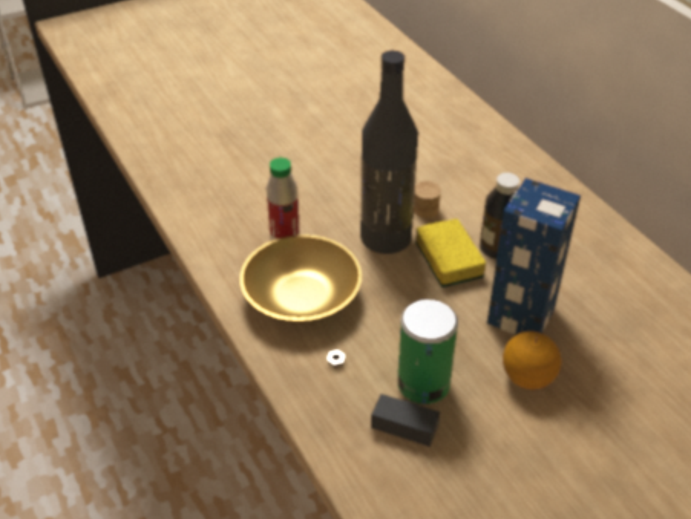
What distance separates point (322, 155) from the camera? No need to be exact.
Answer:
145cm
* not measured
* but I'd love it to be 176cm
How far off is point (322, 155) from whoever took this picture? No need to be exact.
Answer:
145cm
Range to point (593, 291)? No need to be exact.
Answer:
123cm
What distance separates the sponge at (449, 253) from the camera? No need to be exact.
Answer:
124cm
